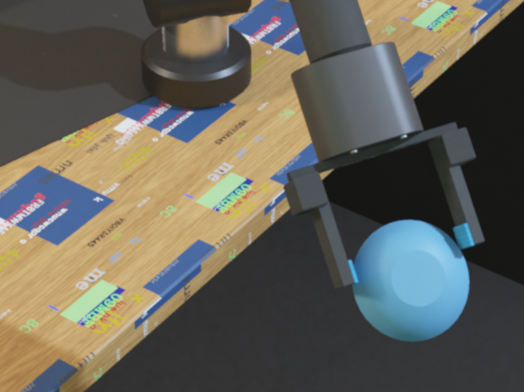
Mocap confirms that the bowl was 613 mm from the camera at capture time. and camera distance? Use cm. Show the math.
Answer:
Distance: about 61.3 cm (from the question)
No estimate is needed, so the answer is 61.3 cm.
